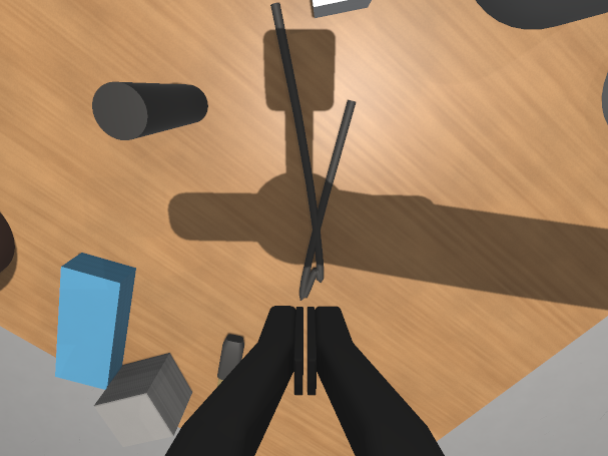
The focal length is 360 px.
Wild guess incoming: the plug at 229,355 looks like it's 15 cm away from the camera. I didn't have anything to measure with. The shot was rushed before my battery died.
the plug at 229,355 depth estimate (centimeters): 25
